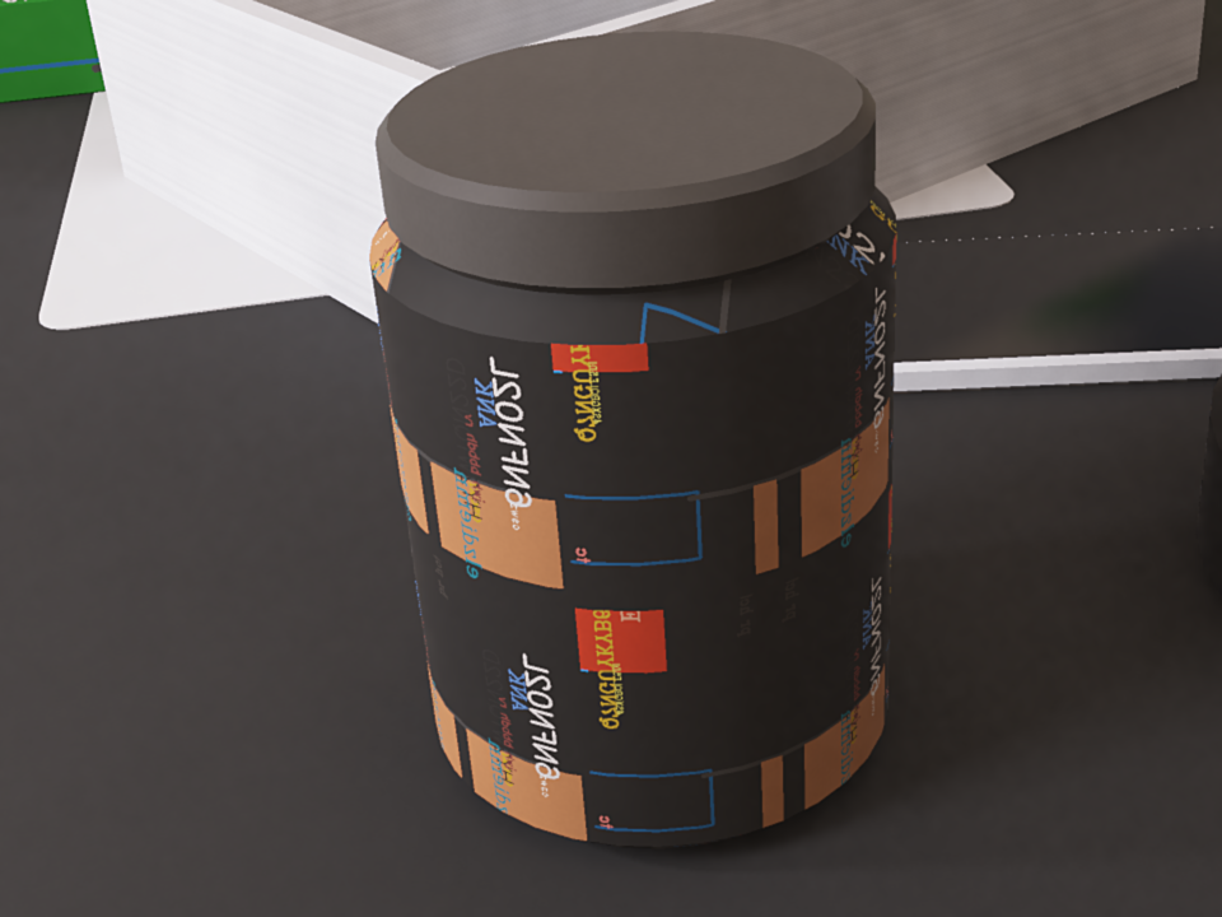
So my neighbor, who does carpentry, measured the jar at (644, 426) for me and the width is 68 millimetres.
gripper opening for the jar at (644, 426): 68 millimetres
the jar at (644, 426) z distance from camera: 217 millimetres
